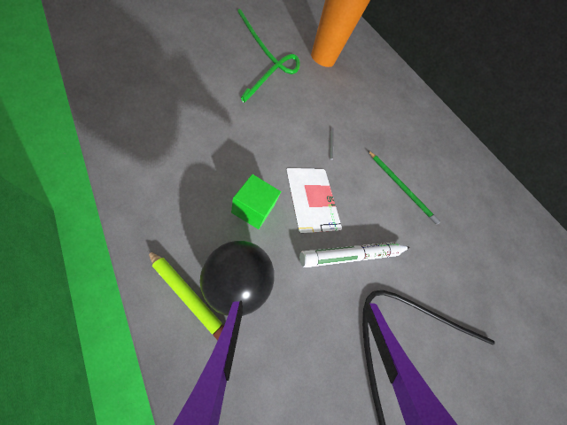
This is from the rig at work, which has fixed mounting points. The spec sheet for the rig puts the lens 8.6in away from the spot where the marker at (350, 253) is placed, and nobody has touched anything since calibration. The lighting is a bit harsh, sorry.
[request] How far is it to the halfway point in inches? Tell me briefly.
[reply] It works out to 4.3in.
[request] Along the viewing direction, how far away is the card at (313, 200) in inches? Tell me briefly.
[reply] 10in from the camera.
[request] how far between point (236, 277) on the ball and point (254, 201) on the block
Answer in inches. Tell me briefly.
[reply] It comes to 3in.
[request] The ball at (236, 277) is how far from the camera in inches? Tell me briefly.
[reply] 5.5in from the camera.
